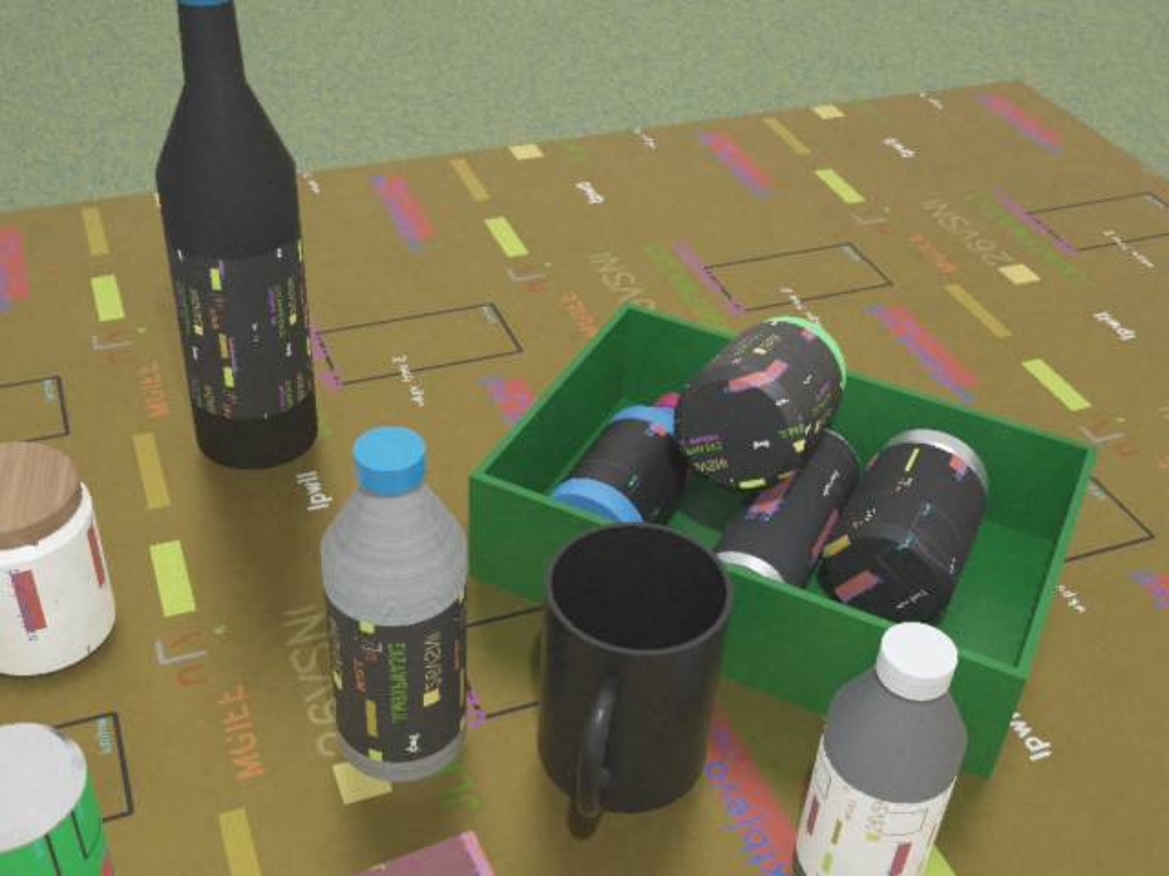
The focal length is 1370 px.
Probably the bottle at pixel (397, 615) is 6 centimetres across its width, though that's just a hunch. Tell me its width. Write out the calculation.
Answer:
Depth ≈ 61.6 cm
Opposite edges: (325, 607), (465, 600)
Size in the image = √((465 − 325)² + (607 − 600)²) = 140 px
Actual size = depth × size in the image ÷ focal length = 61.6 × 140 ÷ 1370 = 6.3 cm
